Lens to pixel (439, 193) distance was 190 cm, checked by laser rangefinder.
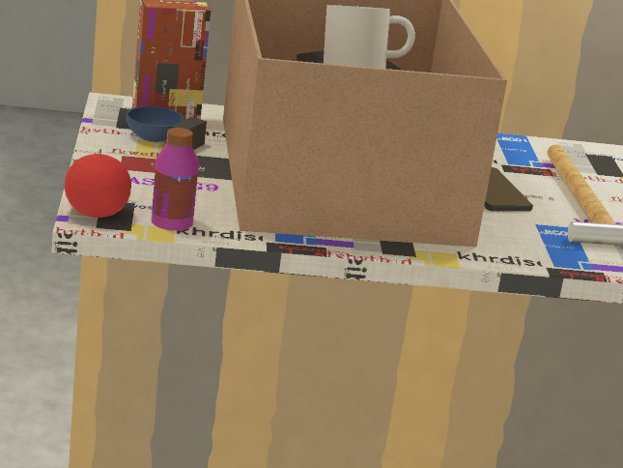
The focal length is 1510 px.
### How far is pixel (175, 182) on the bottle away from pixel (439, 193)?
33 cm

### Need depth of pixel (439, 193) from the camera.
190 cm

